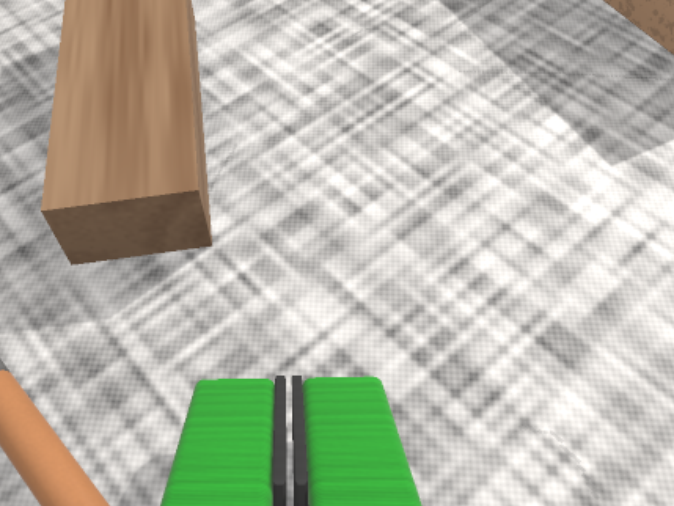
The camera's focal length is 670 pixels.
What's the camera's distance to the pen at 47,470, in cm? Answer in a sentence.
The distance from the camera to the pen at 47,470 is 10.8 centimetres.

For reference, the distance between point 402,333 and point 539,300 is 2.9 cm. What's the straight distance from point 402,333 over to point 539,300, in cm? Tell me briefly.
The straight-line distance between point 402,333 and point 539,300 is 2.9 centimetres.

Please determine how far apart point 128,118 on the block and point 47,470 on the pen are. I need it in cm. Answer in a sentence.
Measured in 3D, the distance from point 128,118 on the block to point 47,470 on the pen is 7.4 centimetres.

